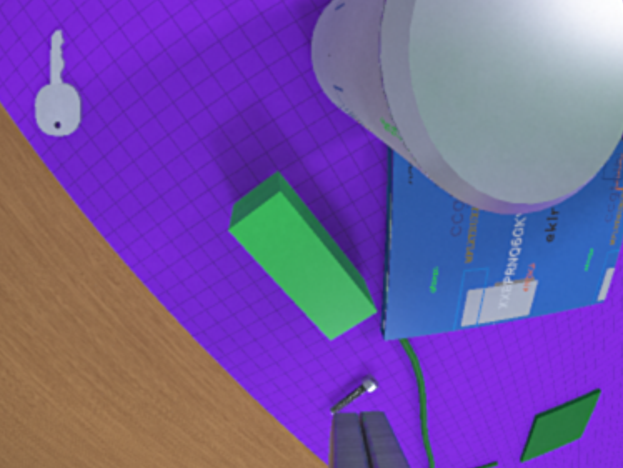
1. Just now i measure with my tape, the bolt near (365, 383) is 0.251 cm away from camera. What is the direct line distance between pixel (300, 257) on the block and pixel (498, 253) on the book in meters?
about 0.117 m
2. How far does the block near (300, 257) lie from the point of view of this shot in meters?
about 0.182 m
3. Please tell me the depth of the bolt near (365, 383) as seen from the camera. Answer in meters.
0.251 cm can't be right. It looks like about 0.251 m.
